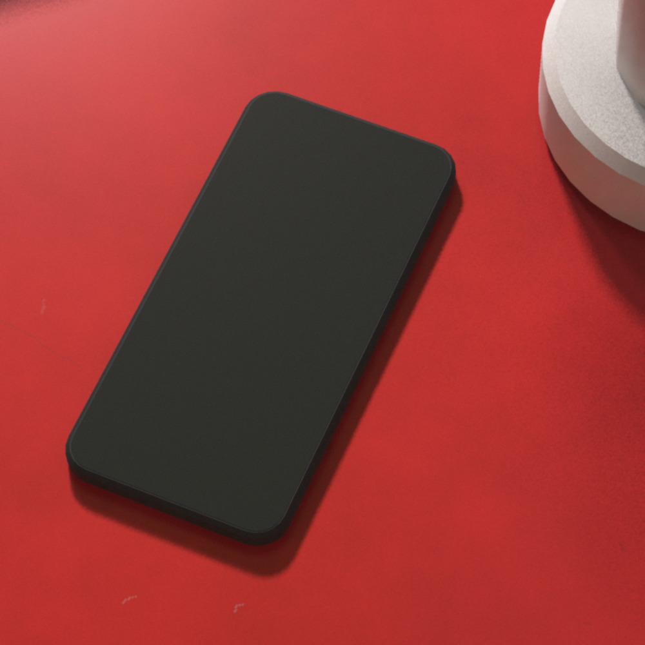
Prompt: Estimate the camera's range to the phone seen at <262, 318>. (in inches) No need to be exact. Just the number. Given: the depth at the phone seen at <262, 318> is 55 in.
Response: 55

